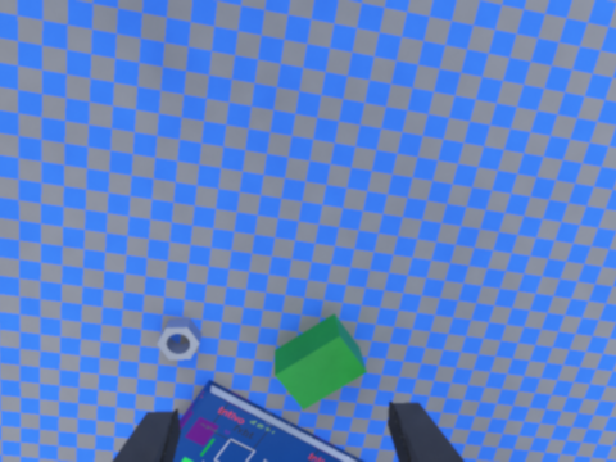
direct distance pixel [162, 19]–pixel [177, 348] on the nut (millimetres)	164
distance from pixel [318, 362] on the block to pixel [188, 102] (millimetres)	143
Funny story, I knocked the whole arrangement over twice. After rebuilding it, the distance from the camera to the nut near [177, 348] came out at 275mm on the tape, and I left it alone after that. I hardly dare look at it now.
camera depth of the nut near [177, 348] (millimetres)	275
